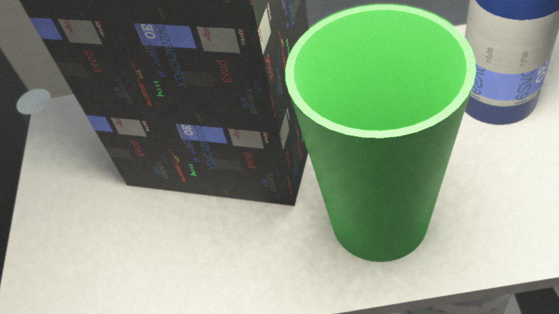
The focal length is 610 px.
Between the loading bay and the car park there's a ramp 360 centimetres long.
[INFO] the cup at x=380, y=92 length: 10.2 centimetres
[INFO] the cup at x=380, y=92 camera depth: 26.8 centimetres
